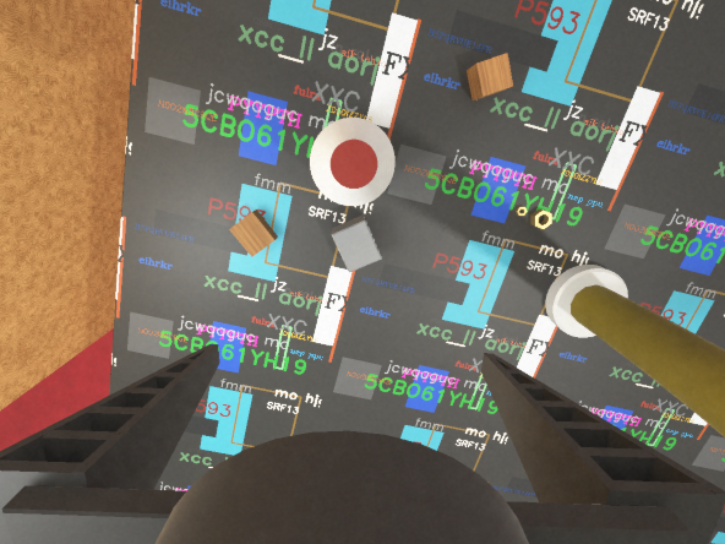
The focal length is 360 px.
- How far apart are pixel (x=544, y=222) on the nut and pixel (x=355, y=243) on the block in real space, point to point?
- around 22.3 cm
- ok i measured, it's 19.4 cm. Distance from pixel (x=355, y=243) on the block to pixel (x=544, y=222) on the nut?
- 19.4 cm
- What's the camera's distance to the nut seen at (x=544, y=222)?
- around 36.7 cm
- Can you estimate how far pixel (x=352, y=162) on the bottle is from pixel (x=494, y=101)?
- around 21.3 cm
